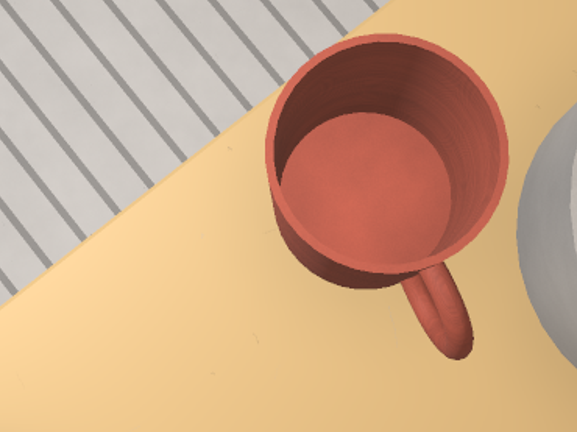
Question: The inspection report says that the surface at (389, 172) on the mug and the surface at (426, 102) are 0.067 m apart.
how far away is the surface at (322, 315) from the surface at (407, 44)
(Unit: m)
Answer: 0.186 m

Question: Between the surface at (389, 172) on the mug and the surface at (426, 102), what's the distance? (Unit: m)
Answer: 0.067 m

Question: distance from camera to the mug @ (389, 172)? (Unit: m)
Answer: 0.545 m

